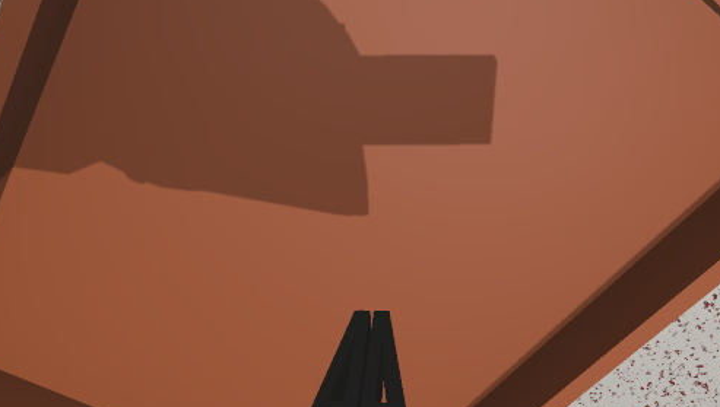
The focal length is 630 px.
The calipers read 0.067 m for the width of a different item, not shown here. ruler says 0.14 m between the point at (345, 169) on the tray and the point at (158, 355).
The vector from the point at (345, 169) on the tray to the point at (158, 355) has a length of 0.14 m.
